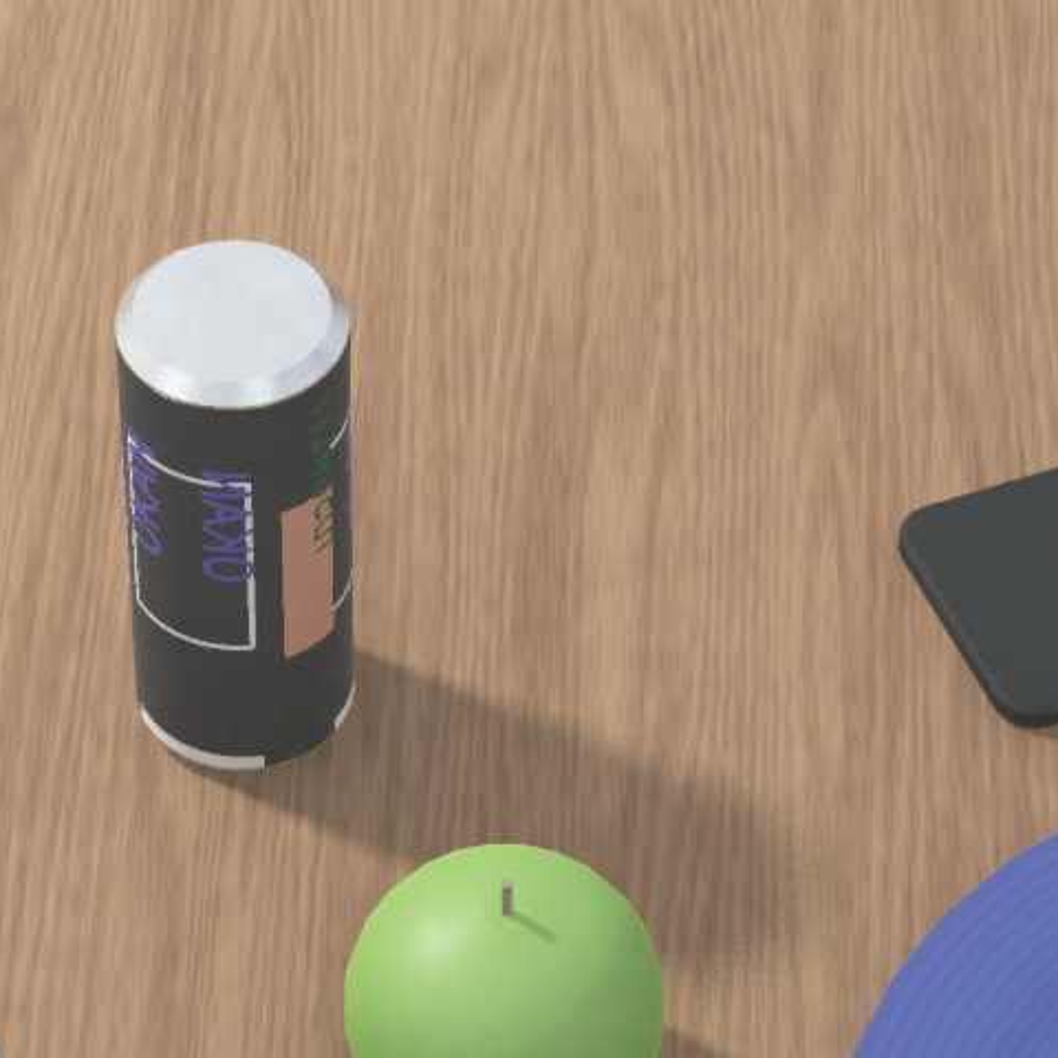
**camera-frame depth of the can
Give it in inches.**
Around 46.6 inches.

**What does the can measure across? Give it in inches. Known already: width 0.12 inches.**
About 2 inches, going by the photo. Is 0.12 inches a typo?

